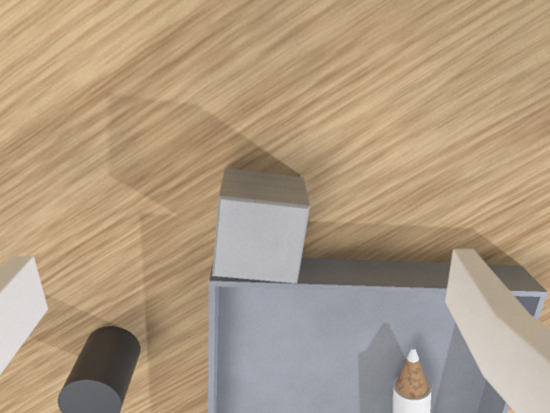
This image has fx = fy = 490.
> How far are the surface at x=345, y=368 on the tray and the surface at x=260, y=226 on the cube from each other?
Close to 10.8 cm.
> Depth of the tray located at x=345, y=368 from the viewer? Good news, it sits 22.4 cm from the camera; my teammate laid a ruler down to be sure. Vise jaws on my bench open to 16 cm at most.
22.4 cm, going by the figure you gave.
